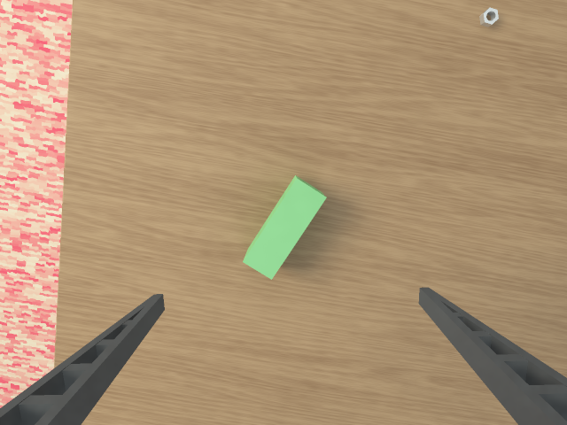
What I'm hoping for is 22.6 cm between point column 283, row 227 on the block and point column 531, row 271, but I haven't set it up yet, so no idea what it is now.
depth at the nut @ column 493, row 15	22.8 cm
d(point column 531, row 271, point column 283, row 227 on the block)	20.5 cm
